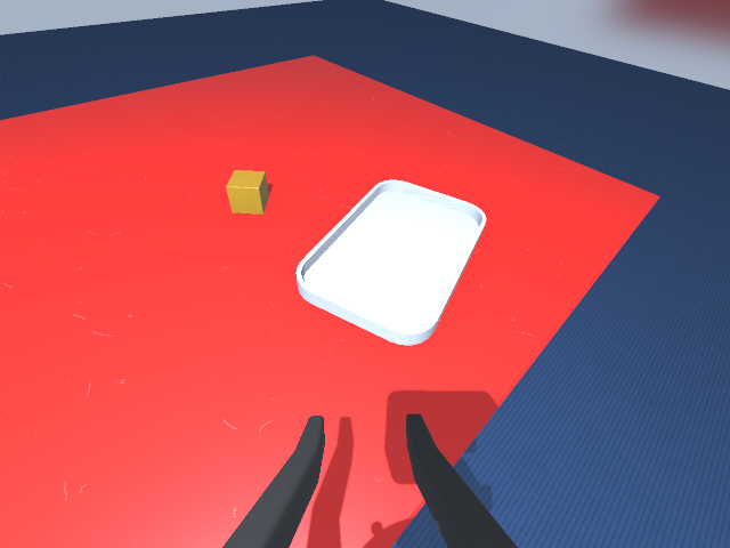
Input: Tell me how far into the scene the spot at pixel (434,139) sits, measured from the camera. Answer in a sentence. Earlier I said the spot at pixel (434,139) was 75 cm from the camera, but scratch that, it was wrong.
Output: It's about 54.8 cm away.
